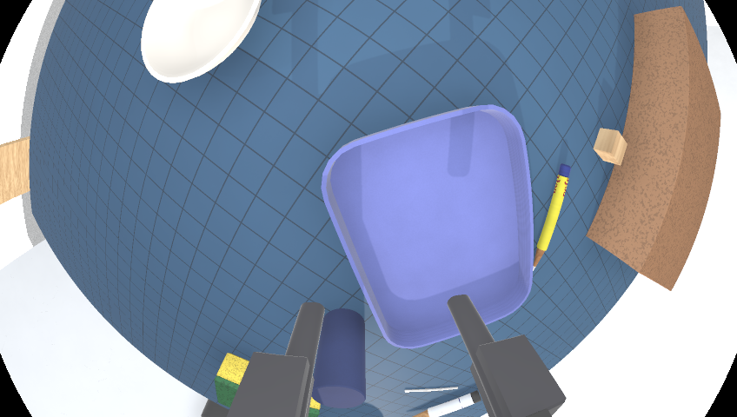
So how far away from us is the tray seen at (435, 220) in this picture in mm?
144

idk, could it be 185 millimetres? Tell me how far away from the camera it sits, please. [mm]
144

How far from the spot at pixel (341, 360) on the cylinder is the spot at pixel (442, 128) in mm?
144

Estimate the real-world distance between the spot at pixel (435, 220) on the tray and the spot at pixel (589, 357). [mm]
525

